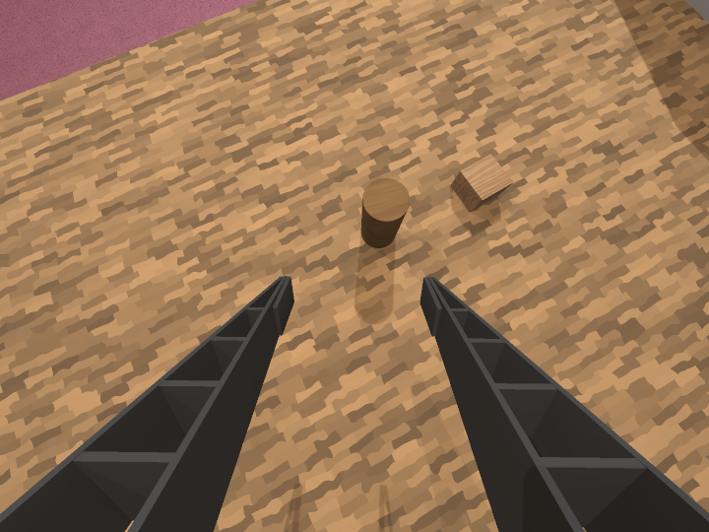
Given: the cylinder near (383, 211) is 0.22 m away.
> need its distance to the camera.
Based on your figure, 0.22 m.
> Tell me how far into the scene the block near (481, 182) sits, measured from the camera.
It's 0.281 m away.
